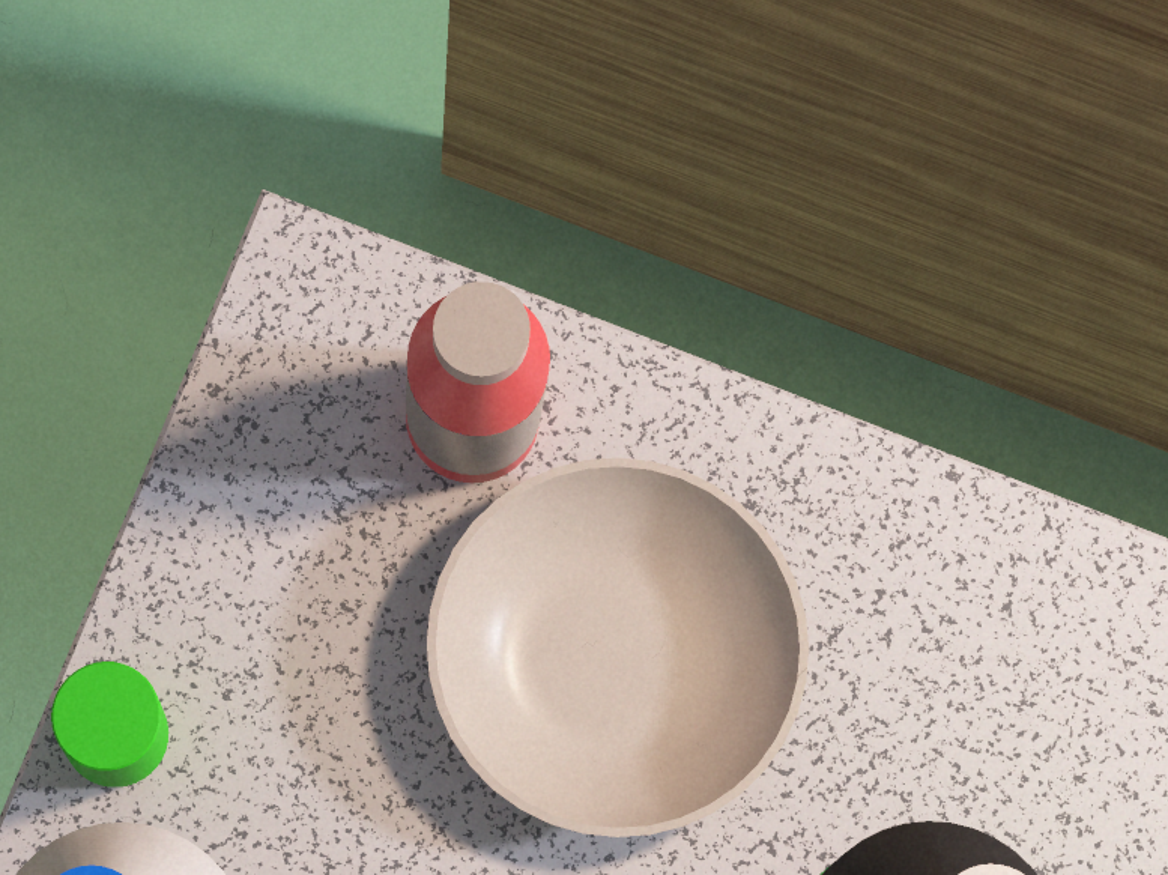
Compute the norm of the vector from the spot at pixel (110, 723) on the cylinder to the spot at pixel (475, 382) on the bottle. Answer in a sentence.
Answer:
The spot at pixel (110, 723) on the cylinder and the spot at pixel (475, 382) on the bottle are 0.17 m apart.
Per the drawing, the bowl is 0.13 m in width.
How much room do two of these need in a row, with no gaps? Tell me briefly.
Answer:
It works out to 0.26 m.
